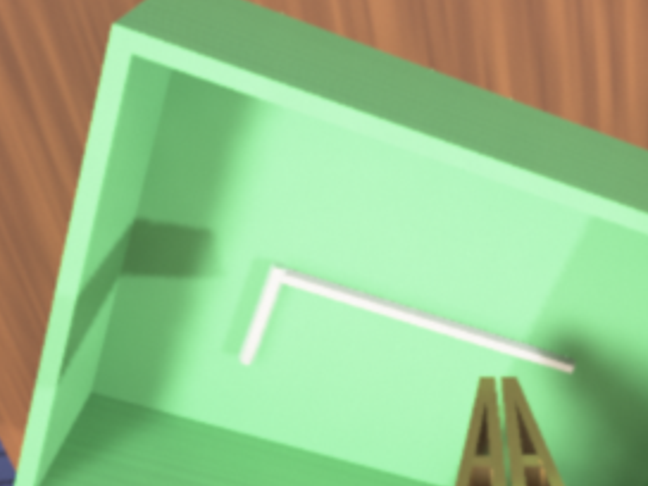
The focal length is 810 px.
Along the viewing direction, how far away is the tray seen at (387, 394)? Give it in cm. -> about 22 centimetres
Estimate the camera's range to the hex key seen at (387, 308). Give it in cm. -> about 20 centimetres
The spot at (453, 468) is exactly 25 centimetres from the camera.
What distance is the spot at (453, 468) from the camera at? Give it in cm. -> 25 centimetres
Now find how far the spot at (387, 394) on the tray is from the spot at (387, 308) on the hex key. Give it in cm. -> about 3 centimetres
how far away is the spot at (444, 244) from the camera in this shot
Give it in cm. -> about 21 centimetres
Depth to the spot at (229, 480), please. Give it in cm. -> about 23 centimetres
